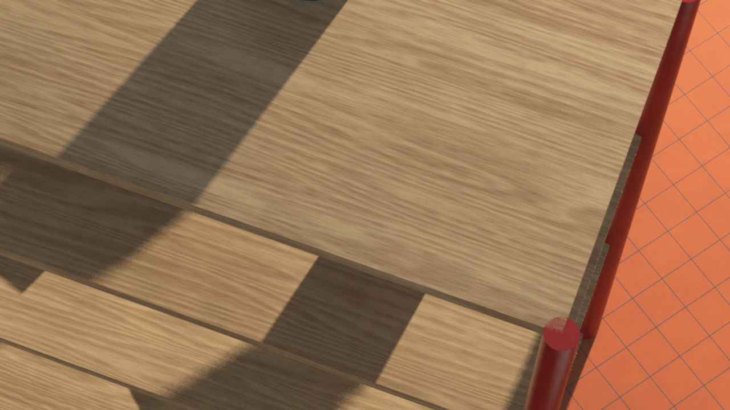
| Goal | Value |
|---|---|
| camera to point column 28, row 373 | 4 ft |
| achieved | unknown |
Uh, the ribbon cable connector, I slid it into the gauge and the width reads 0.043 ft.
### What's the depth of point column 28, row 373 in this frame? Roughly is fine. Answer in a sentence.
Point column 28, row 373 has a depth from the camera of 6 ft.

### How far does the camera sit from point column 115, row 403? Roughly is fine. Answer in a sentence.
Seen from the camera, point column 115, row 403 lies at a depth of 6 ft.

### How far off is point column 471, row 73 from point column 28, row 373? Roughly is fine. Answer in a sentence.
The distance from point column 28, row 373 to point column 471, row 73 is 2 ft.

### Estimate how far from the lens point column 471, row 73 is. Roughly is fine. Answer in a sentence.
In camera coordinates, point column 471, row 73 has a depth of 4 ft.

